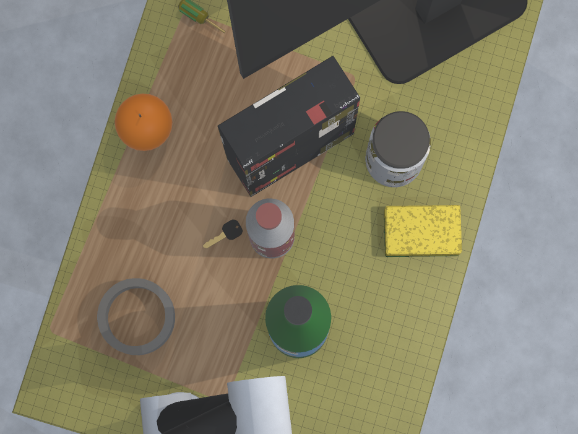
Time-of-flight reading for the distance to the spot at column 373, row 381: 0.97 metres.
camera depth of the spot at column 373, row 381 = 0.97 metres
